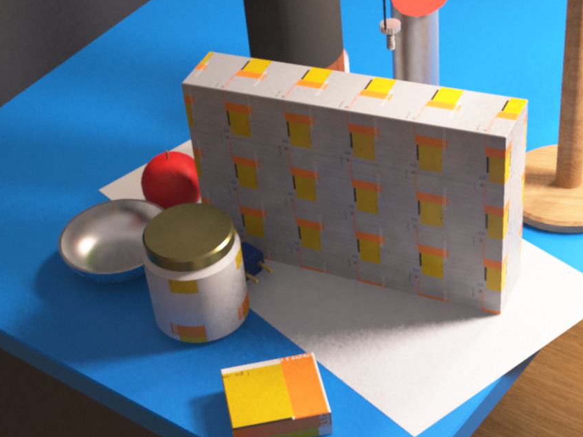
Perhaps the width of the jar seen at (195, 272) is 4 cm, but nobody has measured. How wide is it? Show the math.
Depth ≈ 108.1 cm
Opposite edges: (148, 283), (242, 262)
Apparent size = √((242 − 148)² + (283 − 262)²) = 96 px
Focal length ≈ 1230 px
True size = depth × apparent size ÷ focal length = 108.1 × 96 ÷ 1230 = 8.4 cm
